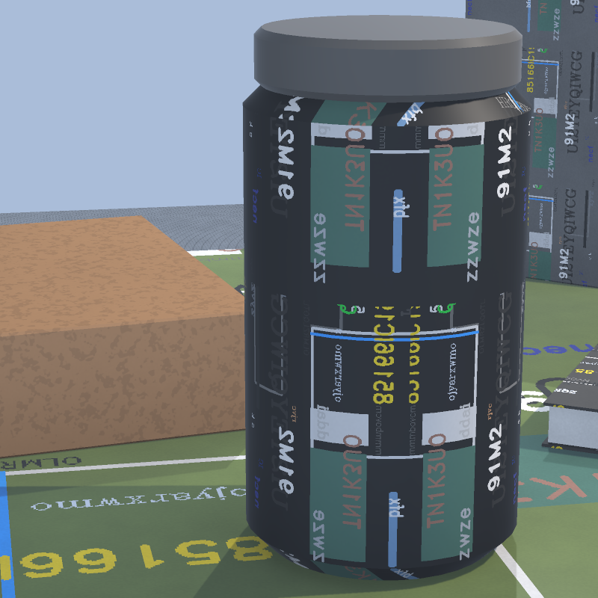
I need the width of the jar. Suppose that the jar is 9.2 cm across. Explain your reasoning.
Actual span = 9.2 cm (as stated)
No estimate is needed, so the answer is 9.2 cm.
